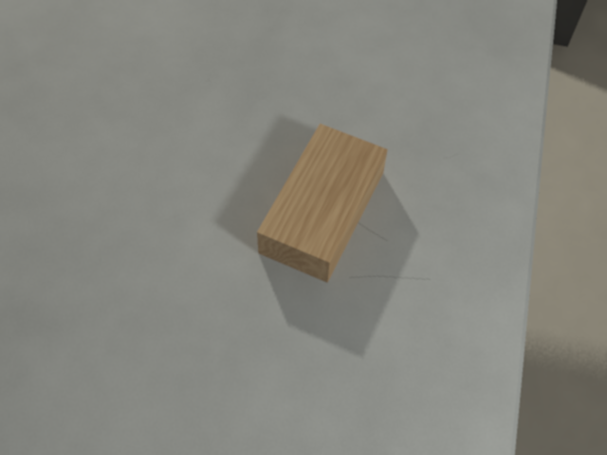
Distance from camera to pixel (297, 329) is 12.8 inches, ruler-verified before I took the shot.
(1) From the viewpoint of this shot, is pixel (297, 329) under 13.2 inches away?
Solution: Yep
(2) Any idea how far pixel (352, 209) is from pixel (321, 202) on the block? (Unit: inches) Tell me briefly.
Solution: I get 0.5 inches.
